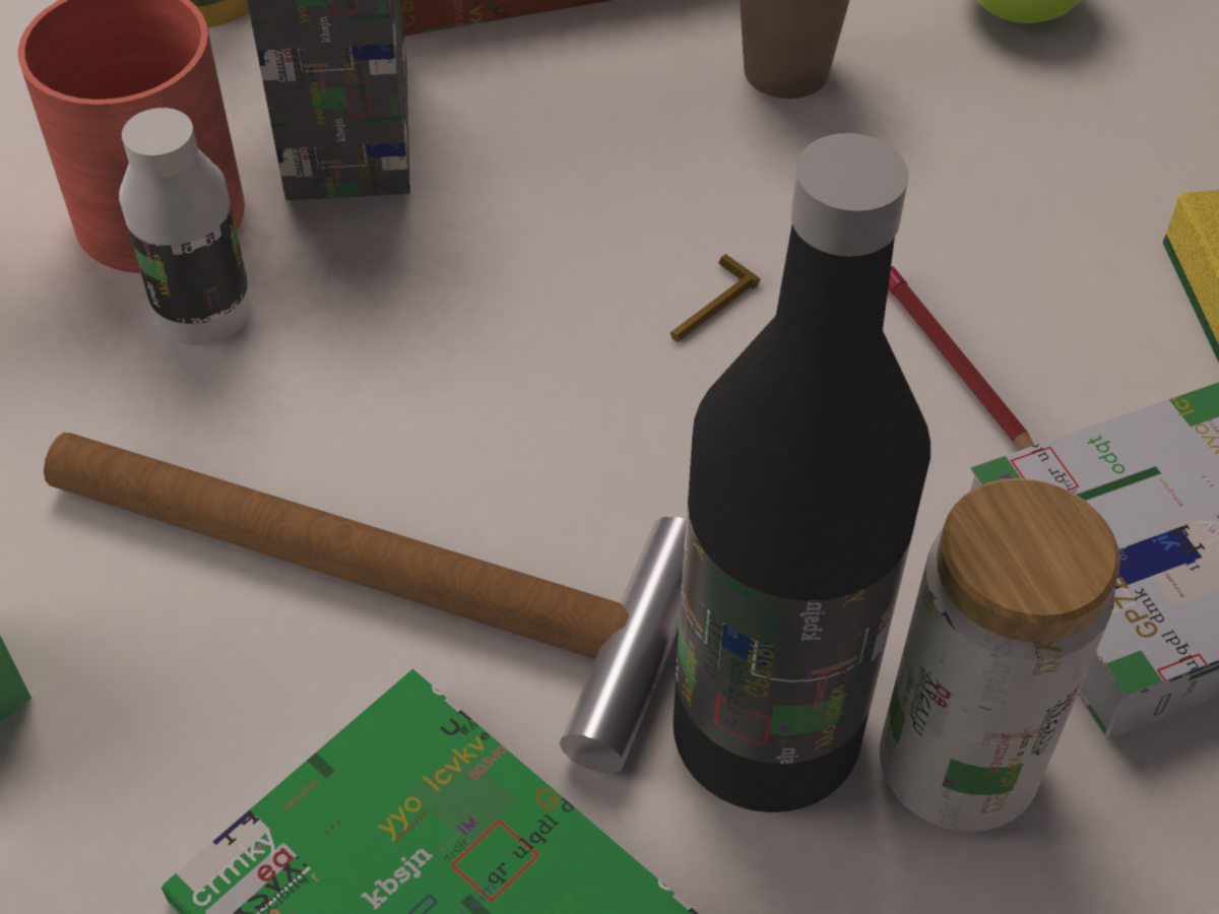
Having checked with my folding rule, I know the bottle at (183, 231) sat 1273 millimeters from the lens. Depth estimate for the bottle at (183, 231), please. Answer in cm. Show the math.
Depth: about 127.3 cm, as given
So the depth is 127.3 cm.
